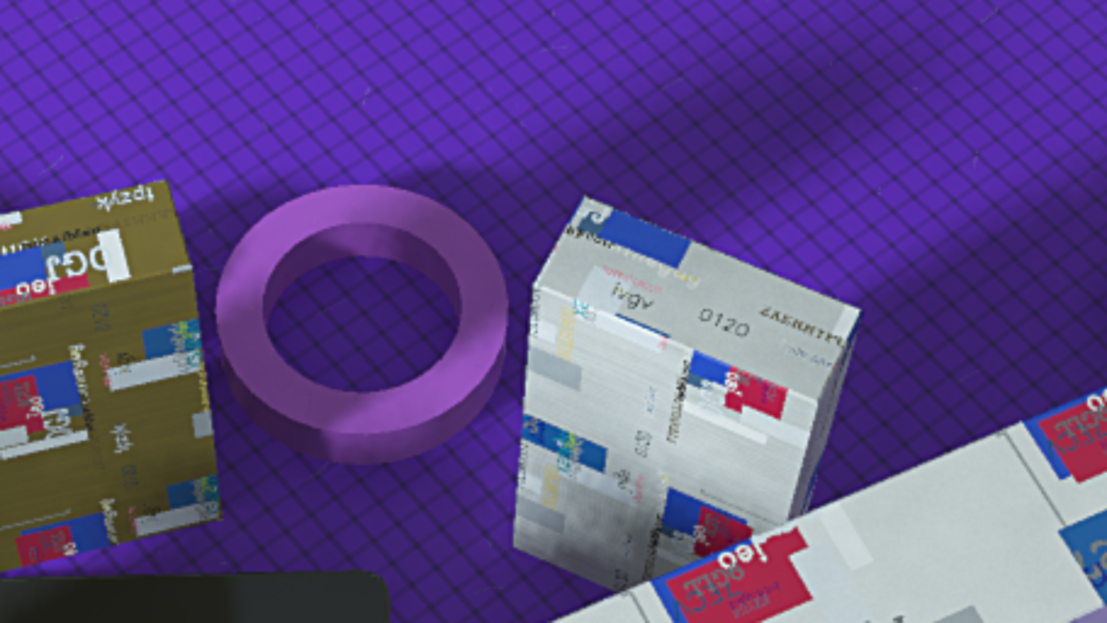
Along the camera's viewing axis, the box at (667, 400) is 34.8 inches out.
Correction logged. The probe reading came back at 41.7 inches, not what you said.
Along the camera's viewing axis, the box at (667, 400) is 41.7 inches out.
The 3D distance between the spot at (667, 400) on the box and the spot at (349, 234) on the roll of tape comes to 10.7 inches.
